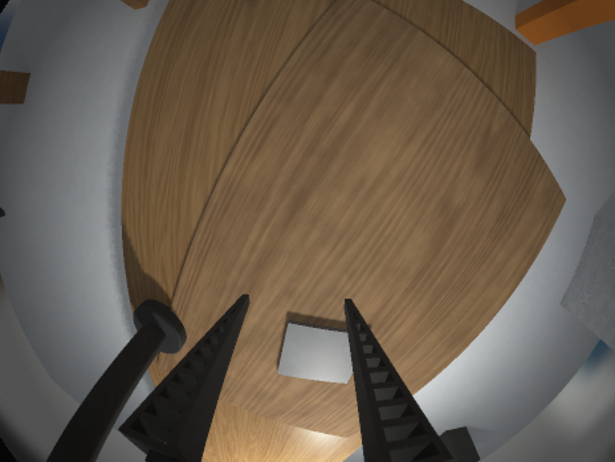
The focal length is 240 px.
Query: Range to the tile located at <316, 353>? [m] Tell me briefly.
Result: It's 0.285 m away.
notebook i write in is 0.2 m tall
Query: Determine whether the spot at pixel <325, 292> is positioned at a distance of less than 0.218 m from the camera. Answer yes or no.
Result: no
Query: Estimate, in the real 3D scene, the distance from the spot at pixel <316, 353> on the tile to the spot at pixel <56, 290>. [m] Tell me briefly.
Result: roughly 2.289 m
